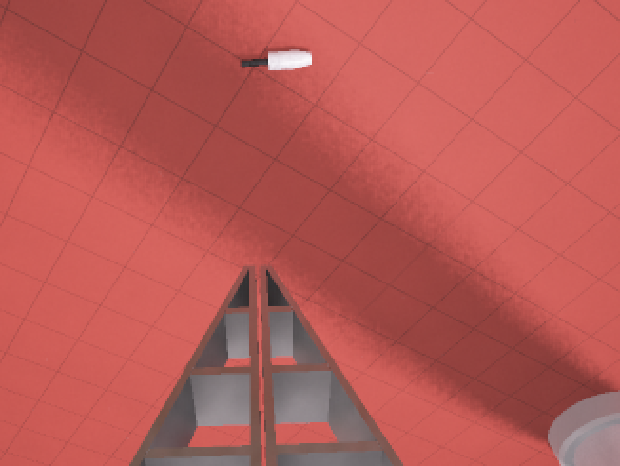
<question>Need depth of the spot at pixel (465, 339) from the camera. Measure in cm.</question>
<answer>39.4</answer>
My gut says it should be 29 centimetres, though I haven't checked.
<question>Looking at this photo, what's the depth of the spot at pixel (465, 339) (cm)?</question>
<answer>39.4</answer>
